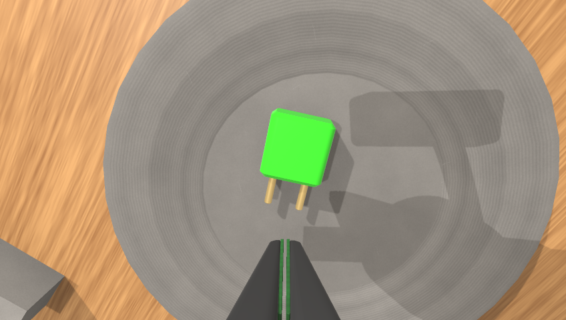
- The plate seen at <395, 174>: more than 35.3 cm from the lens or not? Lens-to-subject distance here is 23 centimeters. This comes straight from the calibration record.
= no
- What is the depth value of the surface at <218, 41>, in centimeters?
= 19.6
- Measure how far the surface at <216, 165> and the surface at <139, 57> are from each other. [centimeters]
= 8.8
